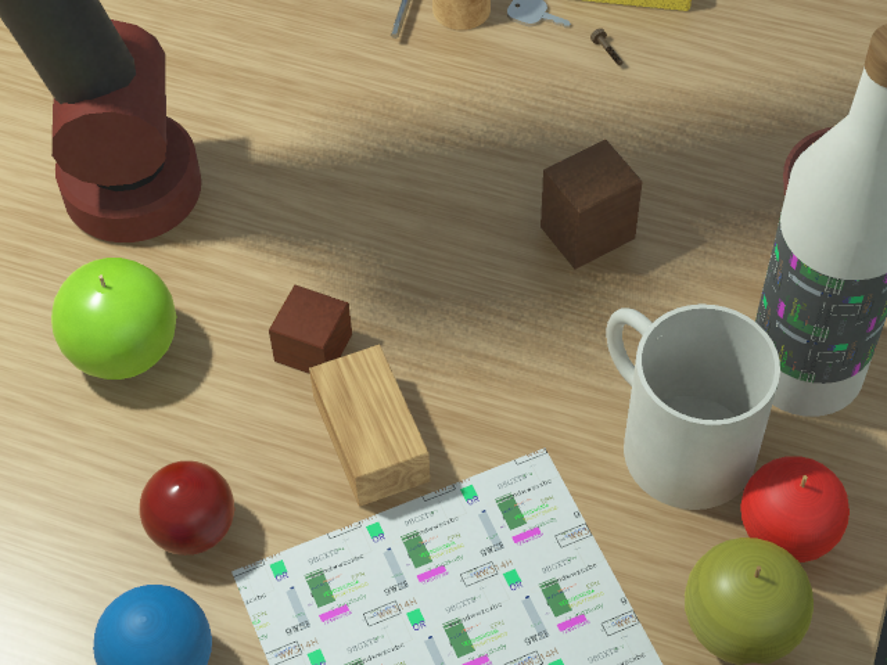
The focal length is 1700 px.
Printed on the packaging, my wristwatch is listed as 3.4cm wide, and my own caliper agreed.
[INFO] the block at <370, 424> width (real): 5.2cm
